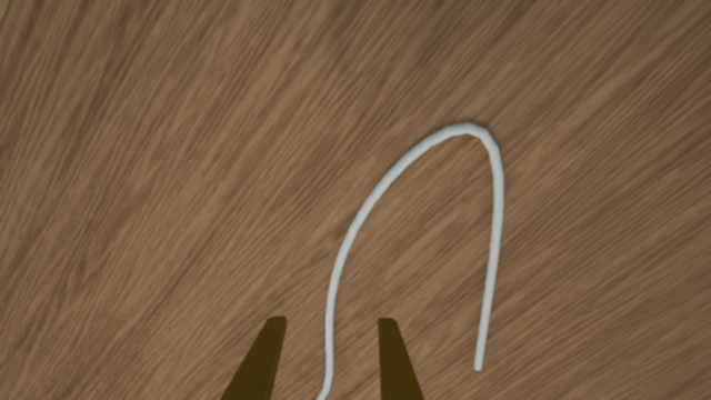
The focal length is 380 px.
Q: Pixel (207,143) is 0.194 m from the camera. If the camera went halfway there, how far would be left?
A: 0.097 m.
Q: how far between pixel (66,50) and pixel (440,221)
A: 0.199 m.
